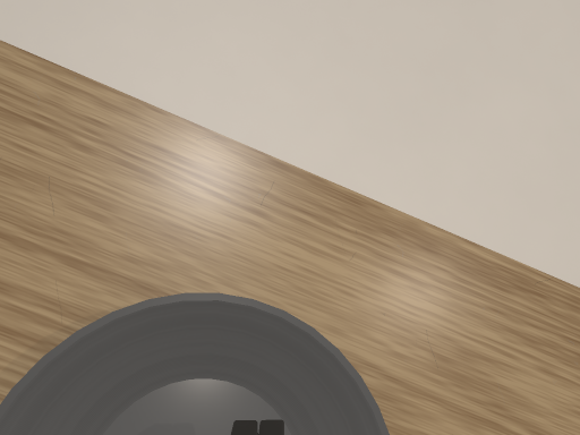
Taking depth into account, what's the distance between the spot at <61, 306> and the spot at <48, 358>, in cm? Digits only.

3

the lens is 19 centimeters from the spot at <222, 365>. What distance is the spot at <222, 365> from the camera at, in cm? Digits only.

19

